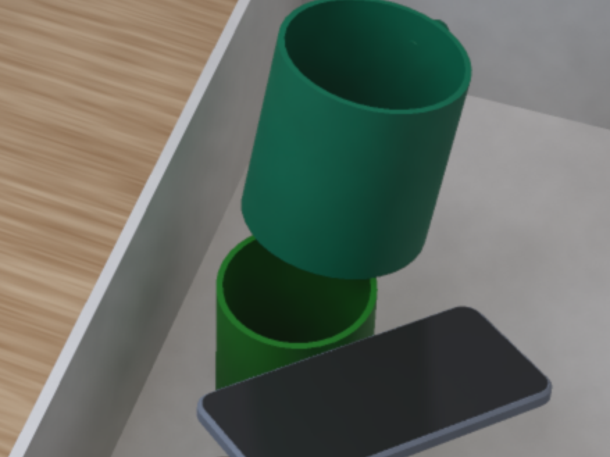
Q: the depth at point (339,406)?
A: 43.7 in
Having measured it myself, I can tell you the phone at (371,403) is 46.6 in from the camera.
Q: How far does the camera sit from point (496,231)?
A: 54.6 in
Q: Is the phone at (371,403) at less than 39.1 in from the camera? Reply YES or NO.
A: NO
